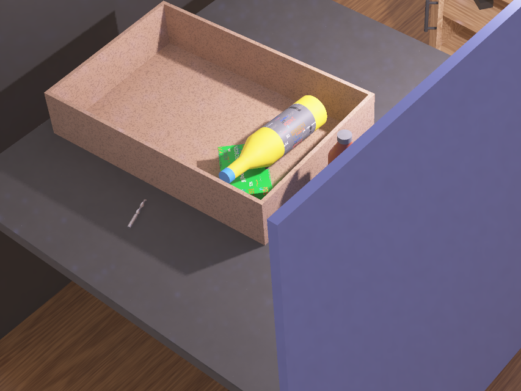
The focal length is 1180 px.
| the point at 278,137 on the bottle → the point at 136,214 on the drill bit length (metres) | 0.3 |
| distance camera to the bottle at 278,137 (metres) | 2.5 |
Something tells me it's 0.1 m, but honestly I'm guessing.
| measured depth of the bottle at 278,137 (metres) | 2.5 |
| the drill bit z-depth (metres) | 2.5 |
